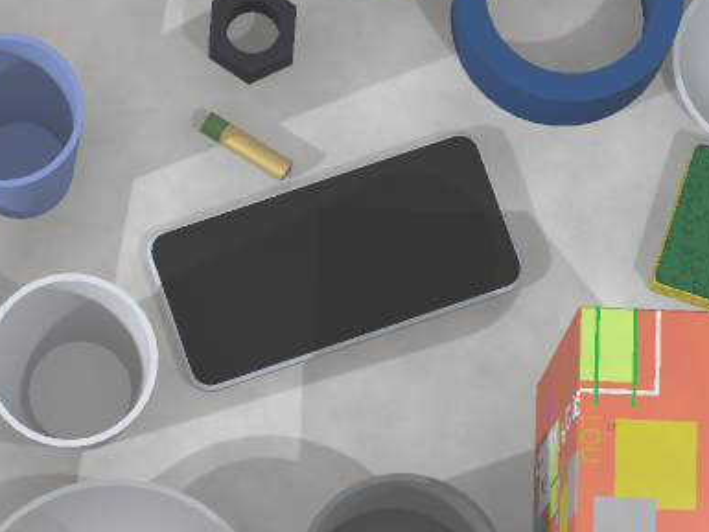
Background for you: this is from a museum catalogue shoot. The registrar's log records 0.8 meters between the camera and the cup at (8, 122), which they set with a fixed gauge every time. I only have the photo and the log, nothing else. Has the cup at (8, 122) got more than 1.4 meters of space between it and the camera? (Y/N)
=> N
